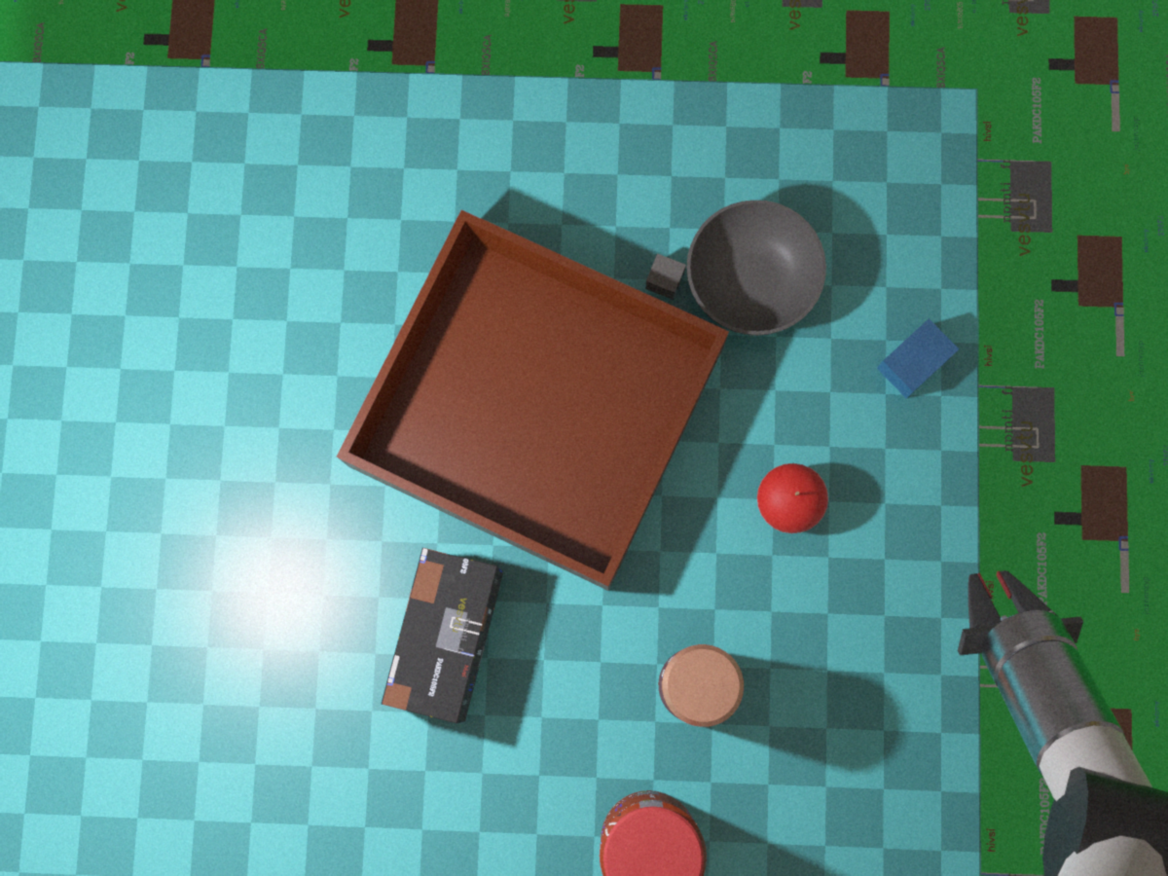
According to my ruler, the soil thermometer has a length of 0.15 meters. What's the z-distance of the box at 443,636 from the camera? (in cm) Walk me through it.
Actual size ~ 13.5 cm
Endpoints: (422, 714), (462, 558)
Size in the image = sqrt((462 - 422)**2 + (714 - 558)**2) = 161 px
Focal length ~ 1510 px
Depth = focal length * actual size / size in the image = 1510 * 13.5 / 161 = 126.6 cm
